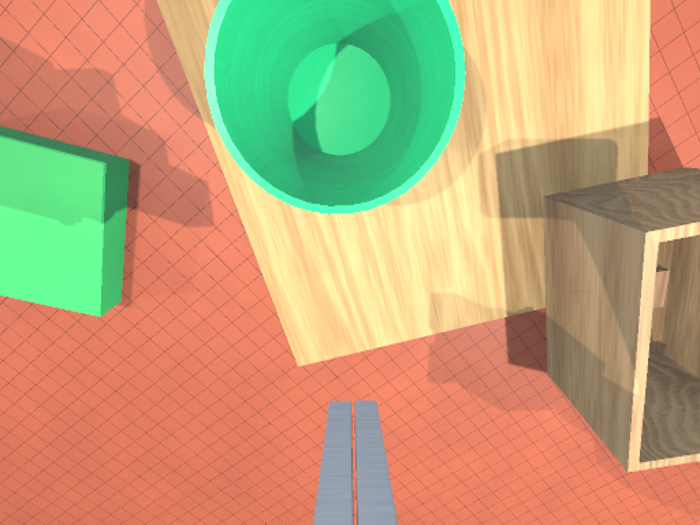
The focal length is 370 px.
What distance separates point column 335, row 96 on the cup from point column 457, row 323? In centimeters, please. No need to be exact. ~16 centimeters
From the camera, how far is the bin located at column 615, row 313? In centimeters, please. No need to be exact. ~17 centimeters
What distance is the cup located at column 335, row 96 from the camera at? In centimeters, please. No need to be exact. ~19 centimeters
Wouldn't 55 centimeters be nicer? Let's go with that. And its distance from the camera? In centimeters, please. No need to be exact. ~19 centimeters
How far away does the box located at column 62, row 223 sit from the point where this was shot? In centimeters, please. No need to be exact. ~19 centimeters
